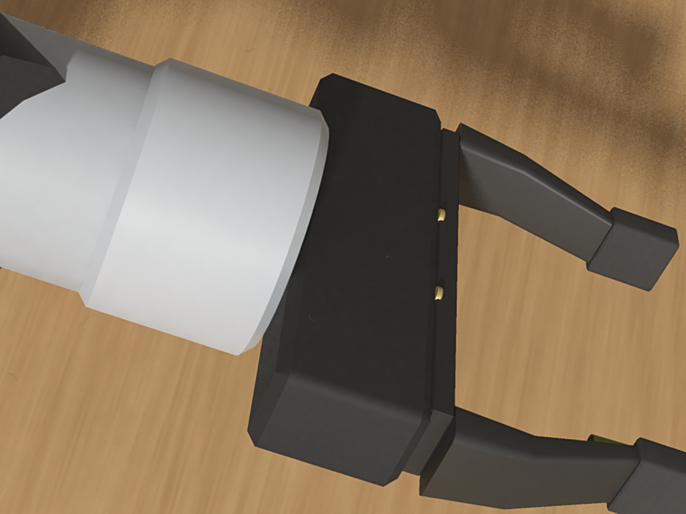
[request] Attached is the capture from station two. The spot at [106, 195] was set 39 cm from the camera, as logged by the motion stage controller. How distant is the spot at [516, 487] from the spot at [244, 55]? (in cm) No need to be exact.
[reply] 37 cm
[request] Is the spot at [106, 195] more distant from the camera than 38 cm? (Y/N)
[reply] Y
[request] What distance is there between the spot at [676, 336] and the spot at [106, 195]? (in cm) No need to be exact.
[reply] 31 cm
